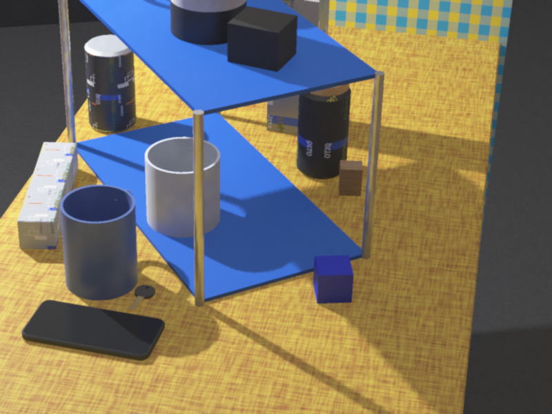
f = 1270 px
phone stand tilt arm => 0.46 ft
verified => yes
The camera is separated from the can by 6 ft.
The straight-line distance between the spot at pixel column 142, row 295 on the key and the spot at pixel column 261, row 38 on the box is 1 ft.
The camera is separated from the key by 5 ft.
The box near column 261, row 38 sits 4 ft from the camera.
